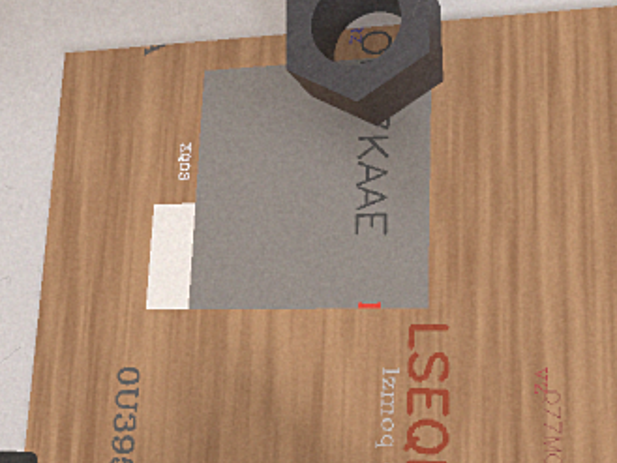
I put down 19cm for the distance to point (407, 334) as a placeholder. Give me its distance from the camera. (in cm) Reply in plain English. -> 21cm or so.
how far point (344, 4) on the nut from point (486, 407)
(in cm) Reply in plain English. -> Somewhere around 12cm.
